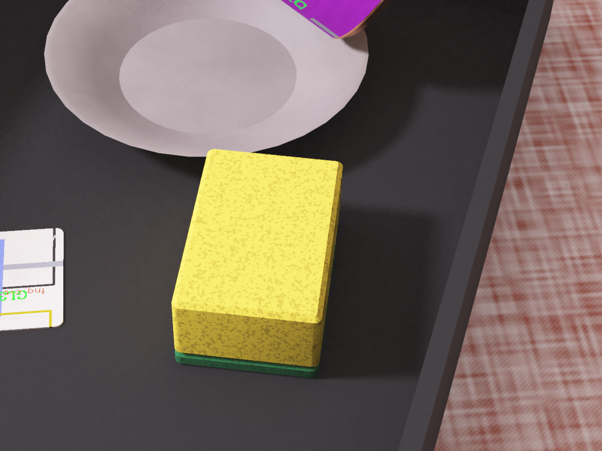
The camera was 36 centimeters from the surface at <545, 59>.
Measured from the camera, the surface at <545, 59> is 36 centimeters away.
